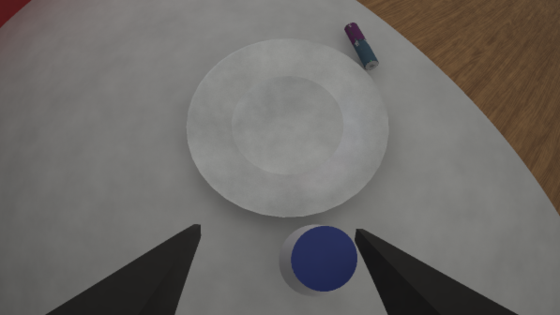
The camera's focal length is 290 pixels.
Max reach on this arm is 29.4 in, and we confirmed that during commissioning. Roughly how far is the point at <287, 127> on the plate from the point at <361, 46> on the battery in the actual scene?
About 5.4 in apart.
